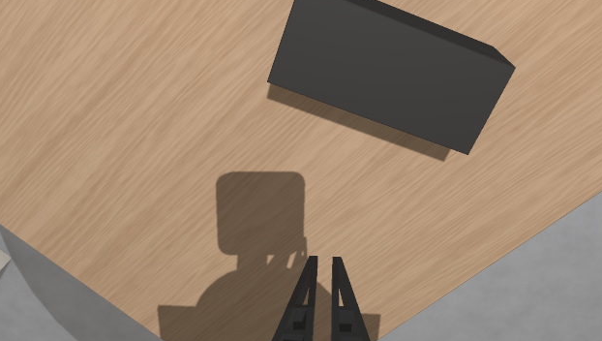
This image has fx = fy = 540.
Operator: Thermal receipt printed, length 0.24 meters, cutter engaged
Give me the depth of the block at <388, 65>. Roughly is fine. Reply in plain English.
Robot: The block at <388, 65> sits 0.25 meters from the camera.
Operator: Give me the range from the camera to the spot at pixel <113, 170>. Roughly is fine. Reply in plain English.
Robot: The spot at pixel <113, 170> is at a depth of 0.33 meters.
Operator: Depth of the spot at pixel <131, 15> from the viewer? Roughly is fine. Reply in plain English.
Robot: The scene depth at the spot at pixel <131, 15> is 0.29 meters.
